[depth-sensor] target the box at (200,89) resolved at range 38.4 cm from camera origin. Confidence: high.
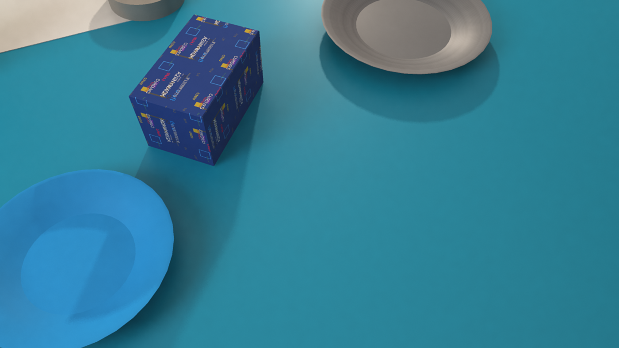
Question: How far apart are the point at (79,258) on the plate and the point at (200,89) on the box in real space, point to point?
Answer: I get 15.5 cm.

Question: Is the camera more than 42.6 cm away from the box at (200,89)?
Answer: No.

